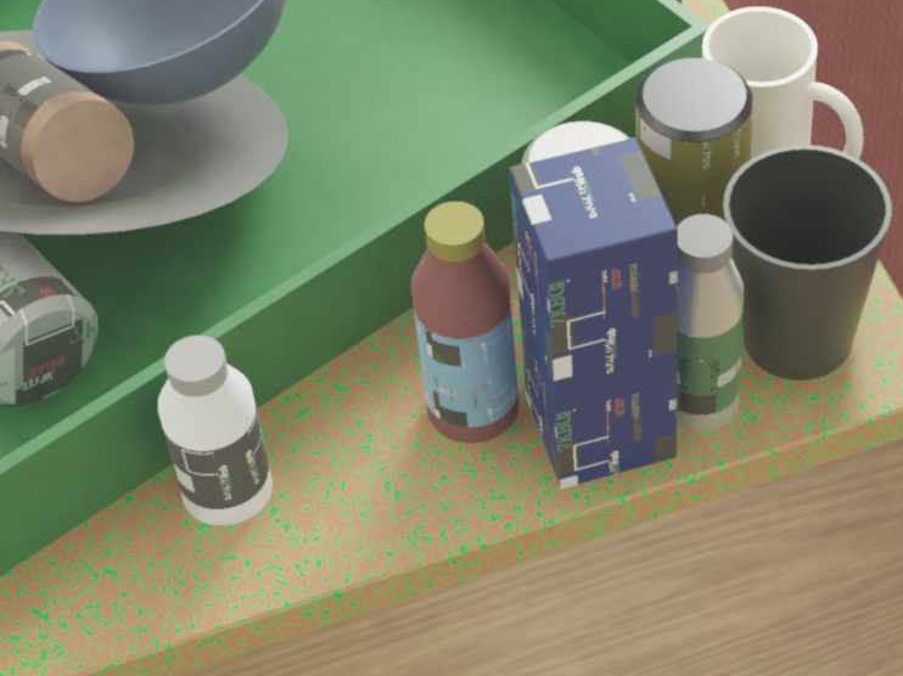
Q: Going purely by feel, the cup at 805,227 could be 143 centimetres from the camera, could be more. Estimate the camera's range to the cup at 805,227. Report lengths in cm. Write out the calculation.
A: Physical size ≈ 13.1 cm
Opposite edges: (759, 366), (825, 147)
Apparent size = √((825 - 759)² + (366 - 147)²) = 229 px
Focal length ≈ 2280 px
Depth = focal length · physical size / apparent size = 2280 · 13.1 / 229 = 130.4 cm
